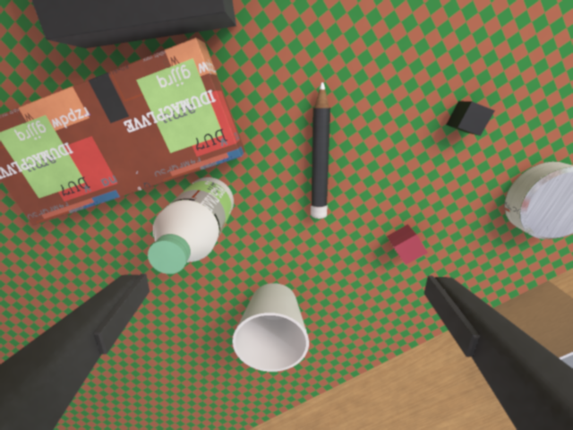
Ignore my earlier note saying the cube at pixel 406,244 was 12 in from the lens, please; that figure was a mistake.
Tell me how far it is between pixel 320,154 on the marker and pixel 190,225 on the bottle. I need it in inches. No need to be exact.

About 6 in

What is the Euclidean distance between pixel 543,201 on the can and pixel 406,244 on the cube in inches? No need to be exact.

About 6 in

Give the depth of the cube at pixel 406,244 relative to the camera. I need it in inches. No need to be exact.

About 14 in

